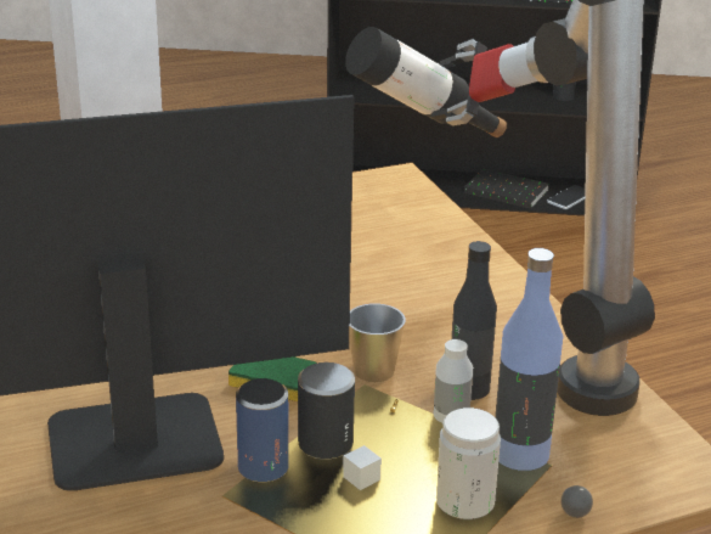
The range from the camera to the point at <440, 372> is 5.7 feet.
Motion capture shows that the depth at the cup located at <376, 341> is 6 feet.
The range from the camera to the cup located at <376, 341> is 6 feet.
